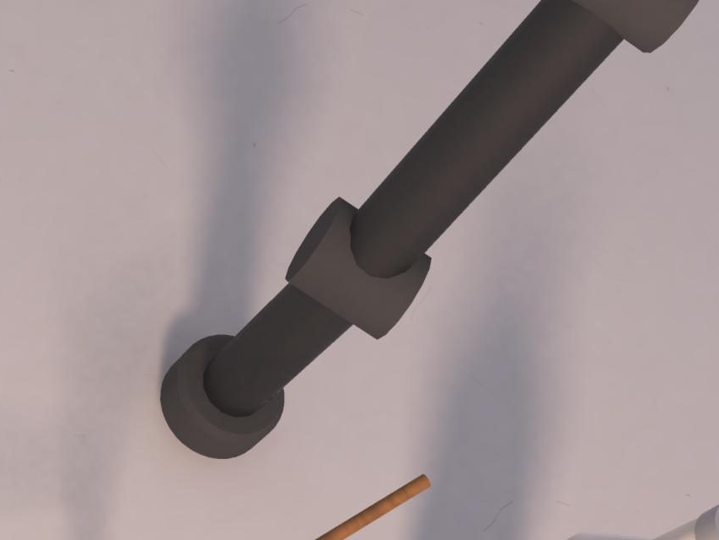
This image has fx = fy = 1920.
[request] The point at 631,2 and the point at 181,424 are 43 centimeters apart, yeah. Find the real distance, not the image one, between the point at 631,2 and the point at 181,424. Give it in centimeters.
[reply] 43
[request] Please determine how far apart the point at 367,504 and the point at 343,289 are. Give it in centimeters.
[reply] 24.5
